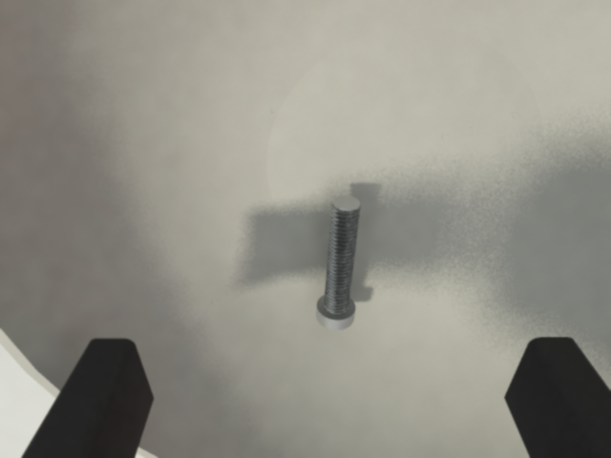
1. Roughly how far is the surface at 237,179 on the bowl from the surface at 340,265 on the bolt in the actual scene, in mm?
approx. 38 mm
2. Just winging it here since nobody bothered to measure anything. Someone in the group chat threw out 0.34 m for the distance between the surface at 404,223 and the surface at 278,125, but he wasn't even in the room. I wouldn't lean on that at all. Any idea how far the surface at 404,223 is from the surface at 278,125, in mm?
approx. 48 mm
